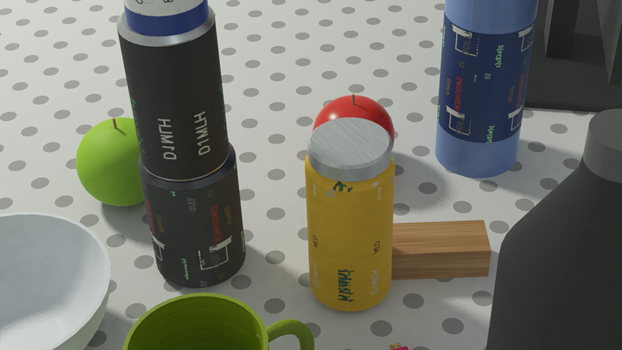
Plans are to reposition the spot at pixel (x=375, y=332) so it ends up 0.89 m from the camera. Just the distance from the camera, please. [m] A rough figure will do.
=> Depth: 0.71 m.
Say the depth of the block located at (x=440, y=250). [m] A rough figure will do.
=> Estimated at 0.73 m.
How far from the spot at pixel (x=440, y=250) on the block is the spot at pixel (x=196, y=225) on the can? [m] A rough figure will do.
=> The distance is about 0.19 m.
